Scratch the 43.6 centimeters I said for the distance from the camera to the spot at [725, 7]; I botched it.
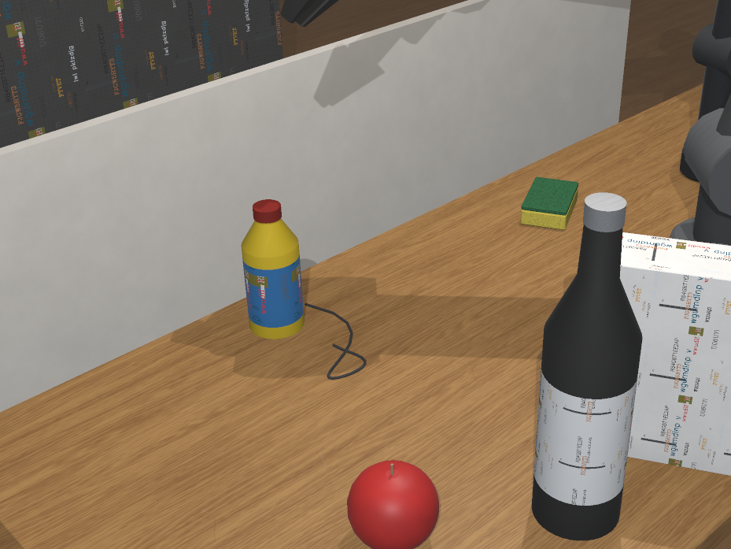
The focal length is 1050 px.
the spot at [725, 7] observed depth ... 134.5 centimeters
